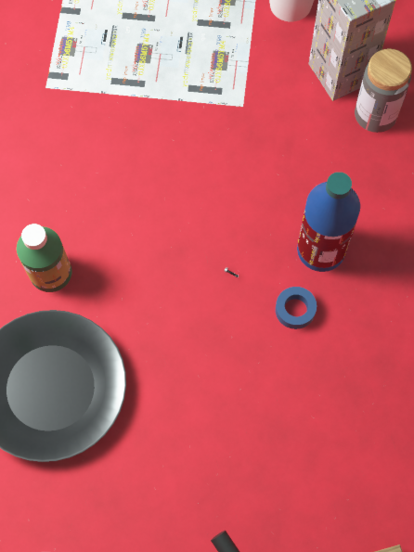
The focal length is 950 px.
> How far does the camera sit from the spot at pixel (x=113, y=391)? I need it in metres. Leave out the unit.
1.25
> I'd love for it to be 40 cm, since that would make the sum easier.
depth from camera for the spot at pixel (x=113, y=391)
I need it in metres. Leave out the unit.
1.25
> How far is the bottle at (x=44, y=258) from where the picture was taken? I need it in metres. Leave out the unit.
1.23
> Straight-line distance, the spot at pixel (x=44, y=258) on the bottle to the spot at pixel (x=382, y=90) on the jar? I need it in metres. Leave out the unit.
0.51
